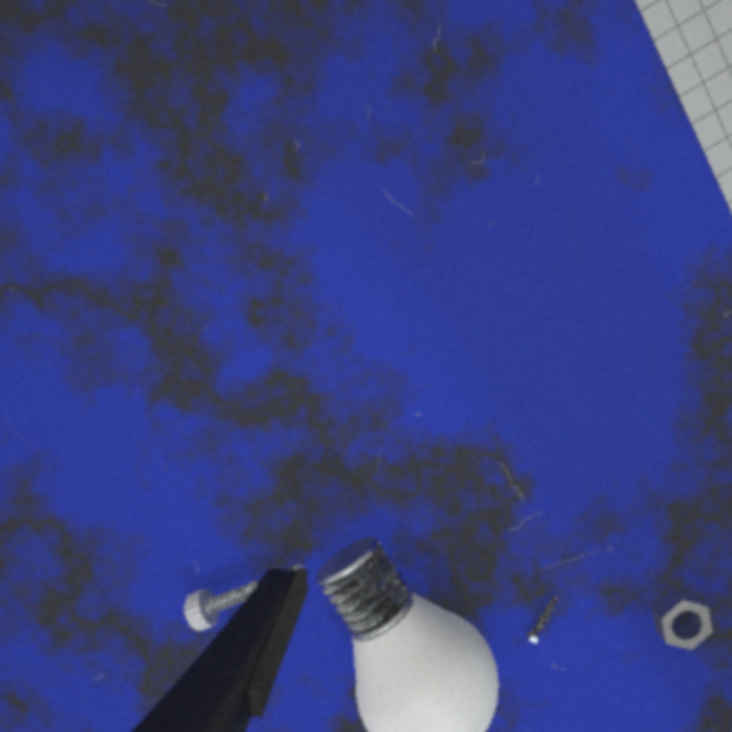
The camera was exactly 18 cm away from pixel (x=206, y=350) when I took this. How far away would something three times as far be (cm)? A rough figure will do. 54
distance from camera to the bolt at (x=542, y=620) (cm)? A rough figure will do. 17
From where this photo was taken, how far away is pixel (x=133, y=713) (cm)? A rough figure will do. 19
